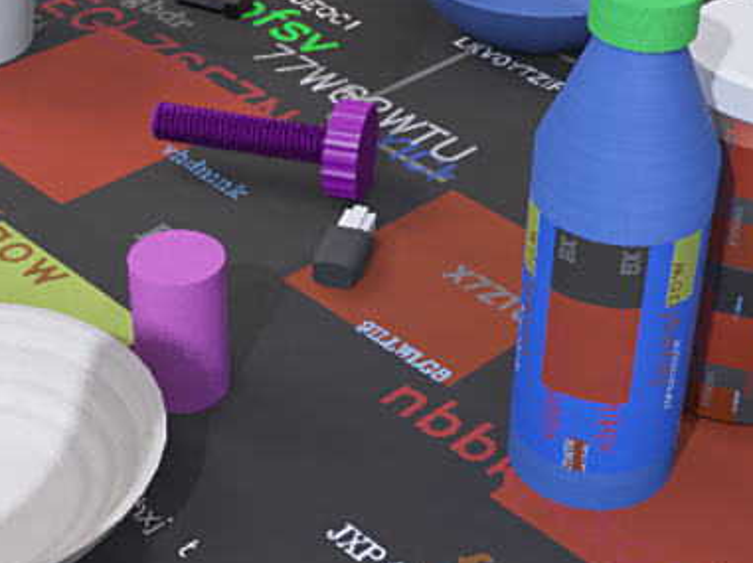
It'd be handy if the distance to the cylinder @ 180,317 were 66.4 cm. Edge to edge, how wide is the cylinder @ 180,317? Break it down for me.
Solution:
Distance from the camera ~ 55.1 cm
Endpoints: (132, 323), (225, 320)
Apparent span = sqrt((225 - 132)**2 + (323 - 320)**2) = 93 px
Focal length ~ 1720 px
True span = distance from the camera * apparent span / focal length = 55.1 * 93 / 1720 = 3.0 cm
